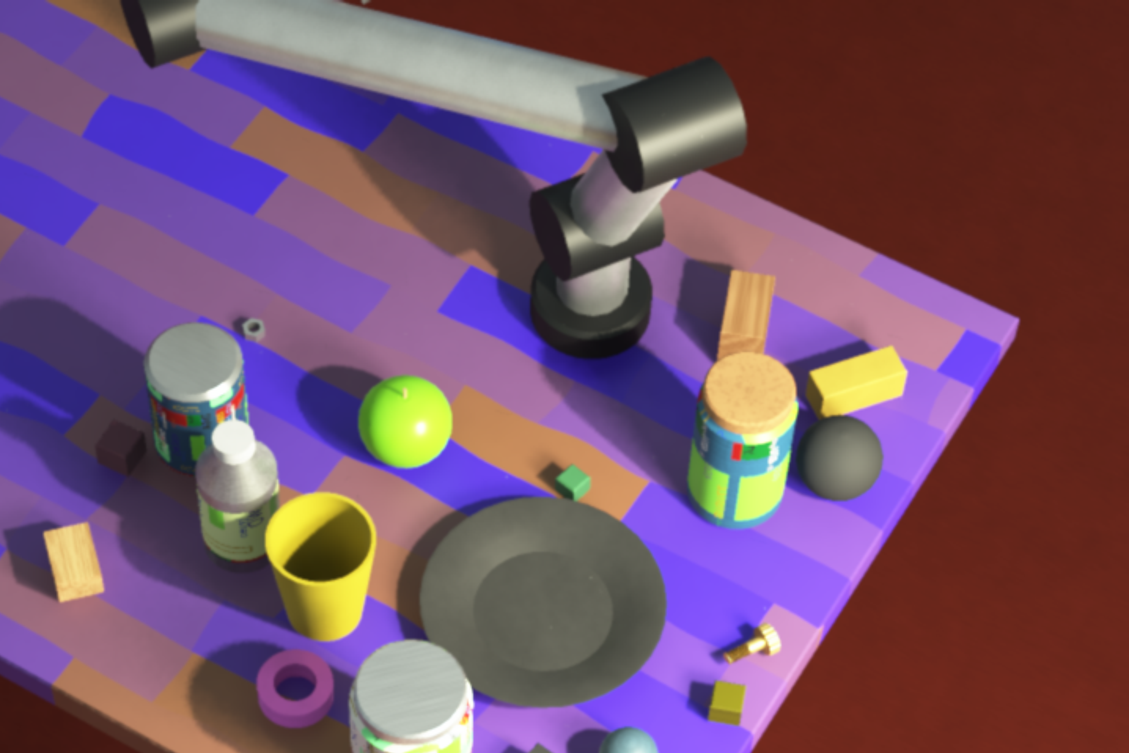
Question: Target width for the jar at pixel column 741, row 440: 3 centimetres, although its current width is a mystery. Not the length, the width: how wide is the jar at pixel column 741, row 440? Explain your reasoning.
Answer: Depth ≈ 233.2 cm
Opposite edges: (693, 432), (790, 448)
Size in the image = √((790 − 693)² + (448 − 432)²) = 98 px
Focal length ≈ 3150 px
True size = depth × size in the image ÷ focal length = 233.2 × 98 ÷ 3150 = 7.3 cm
